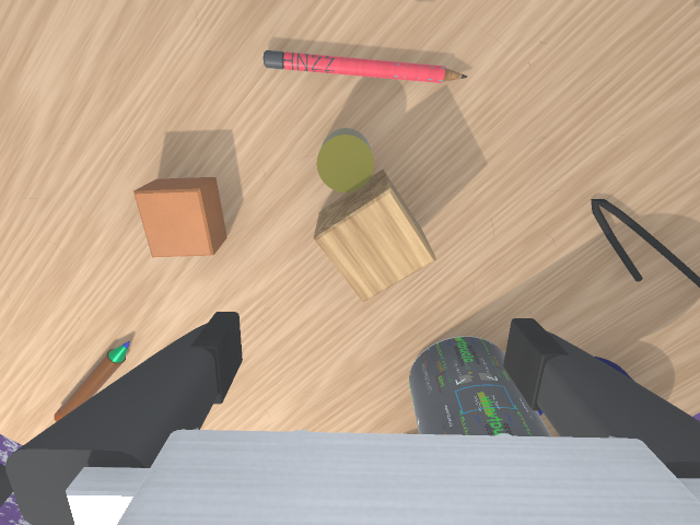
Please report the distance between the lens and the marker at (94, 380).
10.7 in
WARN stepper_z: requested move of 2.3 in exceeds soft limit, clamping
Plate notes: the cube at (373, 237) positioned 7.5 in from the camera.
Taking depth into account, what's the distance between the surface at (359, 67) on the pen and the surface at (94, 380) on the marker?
10.8 in
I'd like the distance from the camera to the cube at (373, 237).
7.5 in
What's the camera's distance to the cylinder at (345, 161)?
7.6 in
